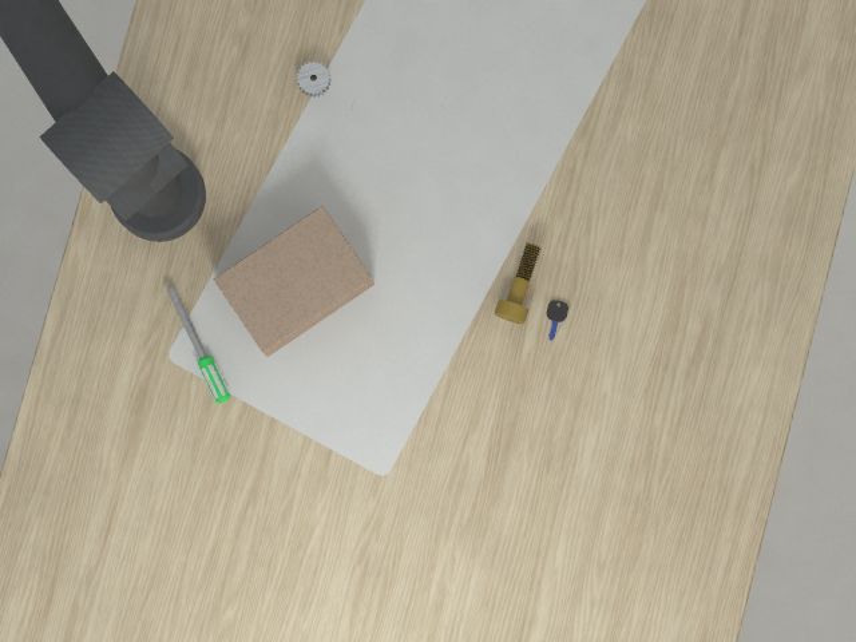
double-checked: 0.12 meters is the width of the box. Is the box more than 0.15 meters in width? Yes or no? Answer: no
